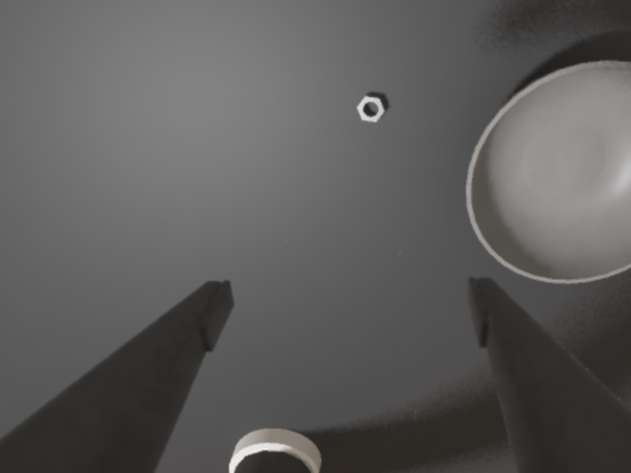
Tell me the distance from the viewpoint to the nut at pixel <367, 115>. Close to 318 mm.
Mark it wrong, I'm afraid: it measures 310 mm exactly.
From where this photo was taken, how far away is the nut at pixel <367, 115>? It's 310 mm away.
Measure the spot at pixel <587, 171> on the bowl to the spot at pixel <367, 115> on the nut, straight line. Straight line: 160 mm.
